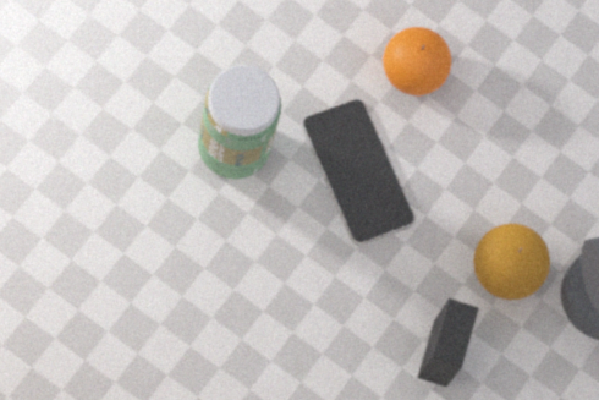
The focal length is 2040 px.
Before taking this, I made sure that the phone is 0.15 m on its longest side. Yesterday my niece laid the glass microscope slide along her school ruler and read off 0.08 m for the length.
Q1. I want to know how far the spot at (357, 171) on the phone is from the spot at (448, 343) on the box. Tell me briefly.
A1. 0.23 m

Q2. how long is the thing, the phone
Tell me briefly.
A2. It's 0.15 m, as stated.

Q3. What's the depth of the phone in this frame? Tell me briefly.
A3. 2.15 m.

